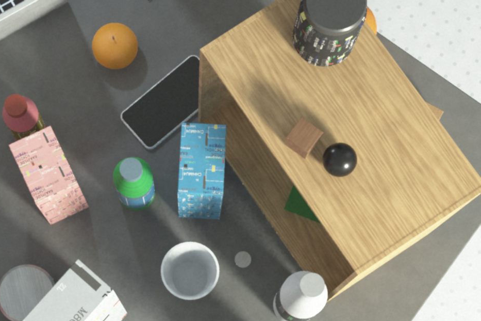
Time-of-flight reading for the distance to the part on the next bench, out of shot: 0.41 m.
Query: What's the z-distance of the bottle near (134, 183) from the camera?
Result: 1.42 m.
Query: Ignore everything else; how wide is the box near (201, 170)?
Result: 0.06 m.
